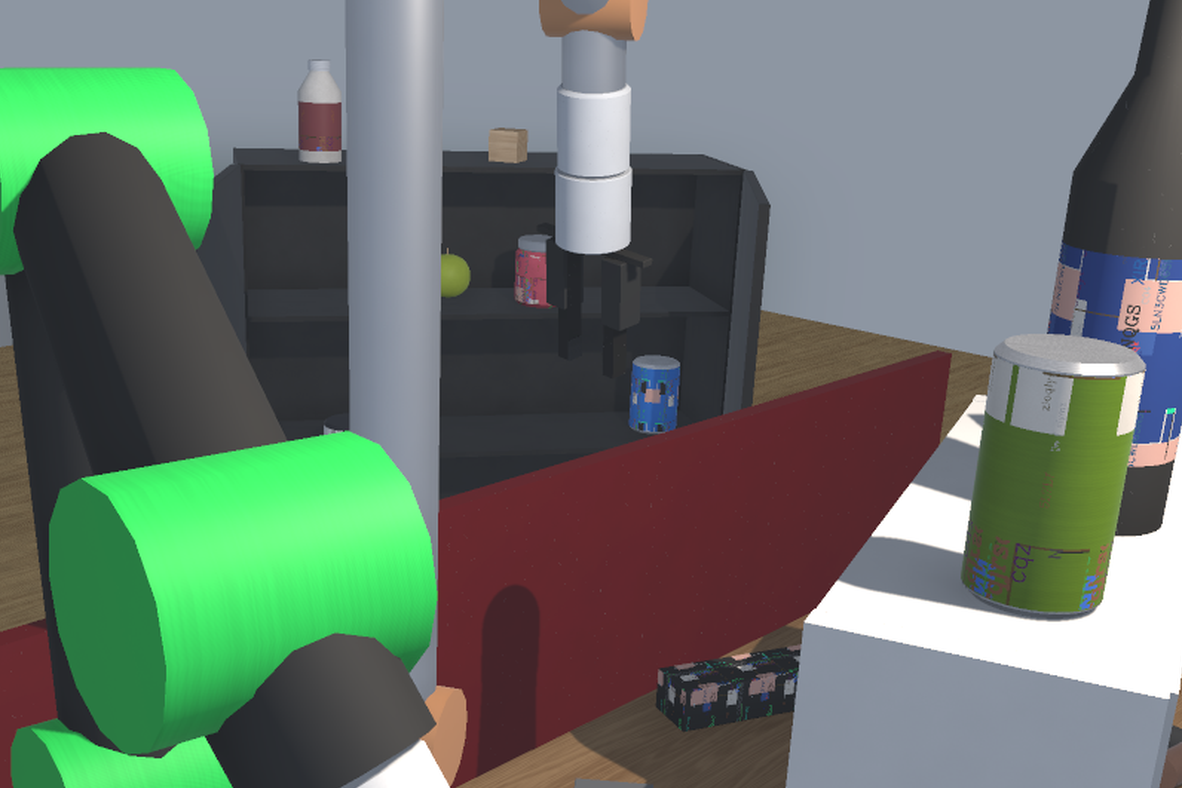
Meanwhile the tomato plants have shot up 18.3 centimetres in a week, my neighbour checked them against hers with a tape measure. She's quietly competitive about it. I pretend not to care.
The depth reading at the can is 65.7 centimetres.
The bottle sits 73.6 centimetres from the camera.
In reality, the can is 6.4 centimetres wide.
